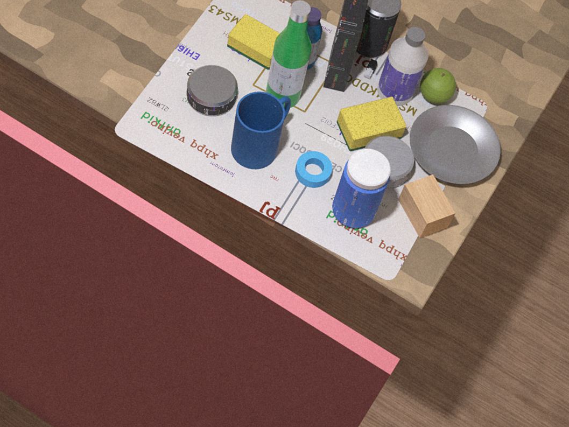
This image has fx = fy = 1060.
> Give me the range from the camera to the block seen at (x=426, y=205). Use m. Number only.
1.69
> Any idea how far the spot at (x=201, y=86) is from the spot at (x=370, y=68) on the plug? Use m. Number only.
0.3
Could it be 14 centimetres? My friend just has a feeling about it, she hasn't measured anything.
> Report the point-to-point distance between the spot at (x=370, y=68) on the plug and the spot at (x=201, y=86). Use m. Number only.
0.3
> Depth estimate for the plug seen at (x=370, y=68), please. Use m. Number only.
1.85
